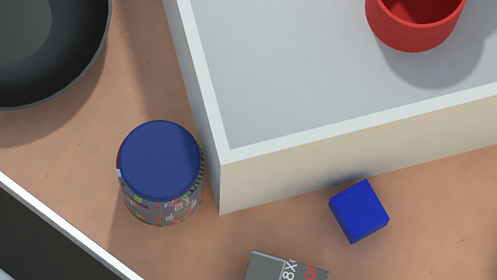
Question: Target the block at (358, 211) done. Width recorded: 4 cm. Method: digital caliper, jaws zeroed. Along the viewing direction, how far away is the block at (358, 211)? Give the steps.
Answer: Actual size = 4.0 cm, as given
Edges: (338, 223), (378, 200)
Size in pixels = √((378 − 338)² + (223 − 200)²) = 46 px
Focal length ≈ 2150 px
Depth = focal length × actual size ÷ size in pixels = 2150 × 4.0 ÷ 46 = 187.0 cm
